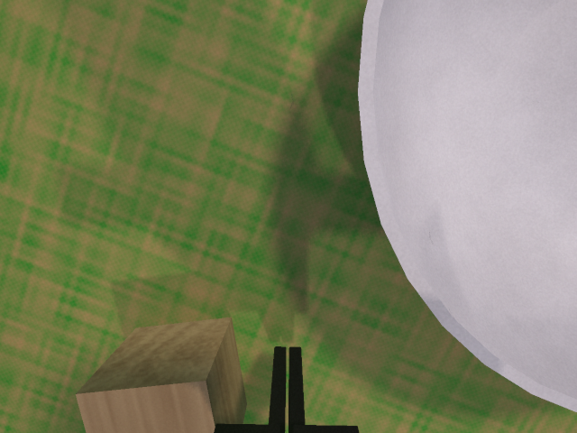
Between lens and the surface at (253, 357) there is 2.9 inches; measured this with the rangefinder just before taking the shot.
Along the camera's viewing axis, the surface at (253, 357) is 2.9 inches out.
